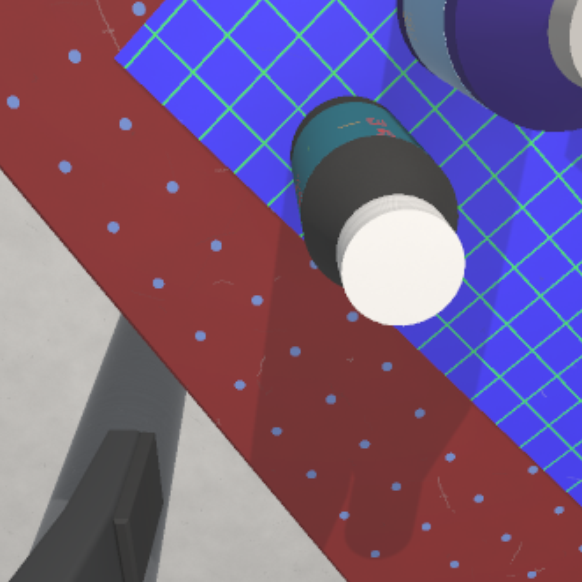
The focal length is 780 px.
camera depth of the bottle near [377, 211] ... 185 millimetres
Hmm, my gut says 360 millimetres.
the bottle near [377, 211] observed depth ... 185 millimetres
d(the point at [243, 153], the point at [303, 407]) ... 115 millimetres
